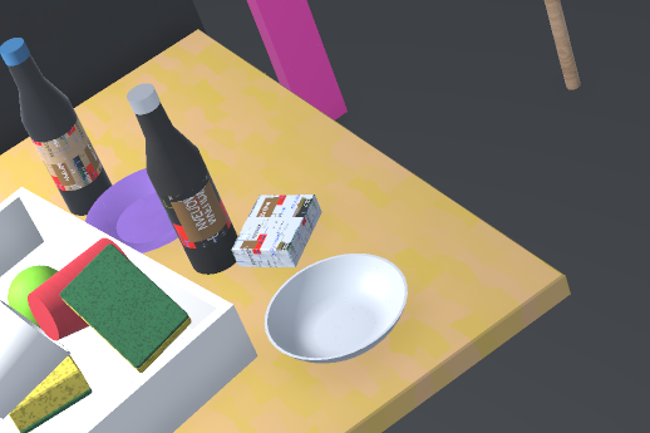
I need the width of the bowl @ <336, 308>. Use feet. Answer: 0.5 ft.
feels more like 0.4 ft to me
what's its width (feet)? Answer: 0.5 ft.
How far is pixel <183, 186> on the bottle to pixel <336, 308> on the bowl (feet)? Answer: 0.7 ft.
